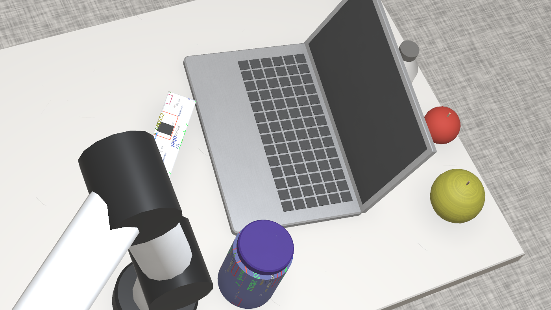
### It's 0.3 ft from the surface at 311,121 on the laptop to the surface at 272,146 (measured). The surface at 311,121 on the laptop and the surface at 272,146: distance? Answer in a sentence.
It comes to 0.3 ft.

